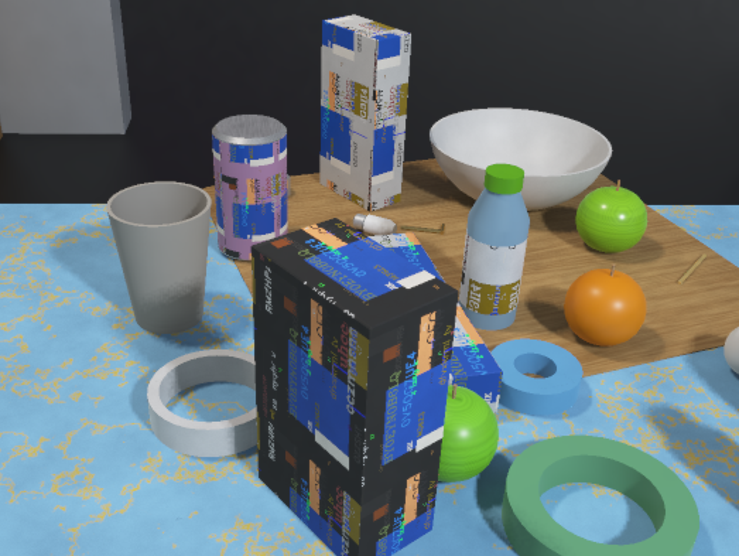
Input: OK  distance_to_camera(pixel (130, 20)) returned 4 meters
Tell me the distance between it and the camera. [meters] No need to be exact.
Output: 4 meters
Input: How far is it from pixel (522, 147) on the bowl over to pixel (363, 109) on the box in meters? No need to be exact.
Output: 0.22 meters
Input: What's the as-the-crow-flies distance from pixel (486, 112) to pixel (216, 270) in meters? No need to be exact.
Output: 0.37 meters
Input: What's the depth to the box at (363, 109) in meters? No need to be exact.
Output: 0.83 meters
